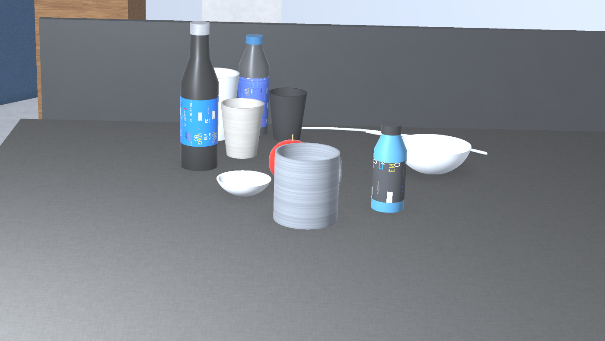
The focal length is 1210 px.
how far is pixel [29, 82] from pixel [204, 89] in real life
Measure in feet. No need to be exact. Roughly 13 feet.
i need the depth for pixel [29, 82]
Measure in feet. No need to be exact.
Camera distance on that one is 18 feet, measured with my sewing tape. 18 feet.
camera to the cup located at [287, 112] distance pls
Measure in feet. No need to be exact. Roughly 7 feet.
